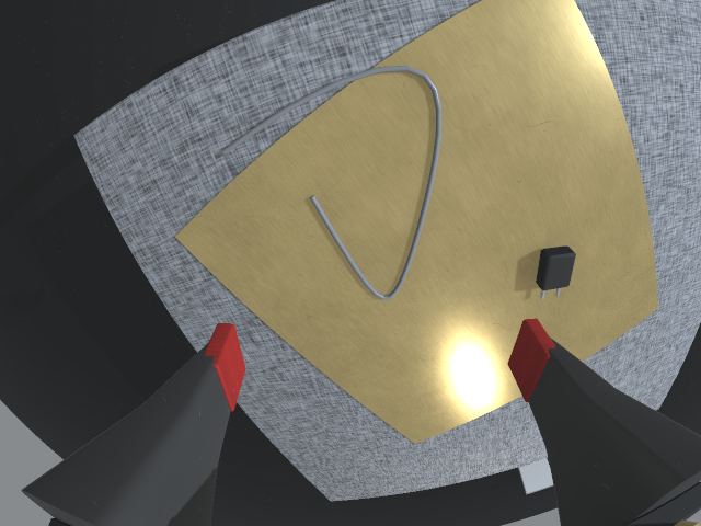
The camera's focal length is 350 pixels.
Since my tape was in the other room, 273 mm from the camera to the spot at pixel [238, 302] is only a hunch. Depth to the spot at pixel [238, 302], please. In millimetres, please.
349 mm
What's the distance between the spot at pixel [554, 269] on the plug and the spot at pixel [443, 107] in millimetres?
187 mm
